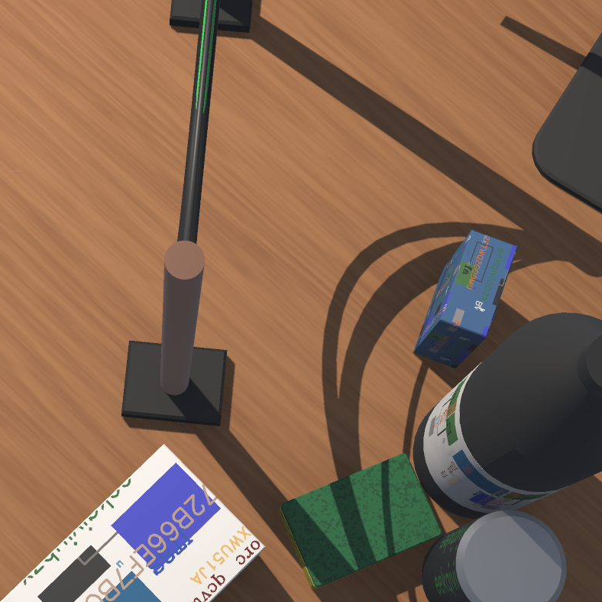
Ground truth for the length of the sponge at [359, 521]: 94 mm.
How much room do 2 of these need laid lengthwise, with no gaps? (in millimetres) 188
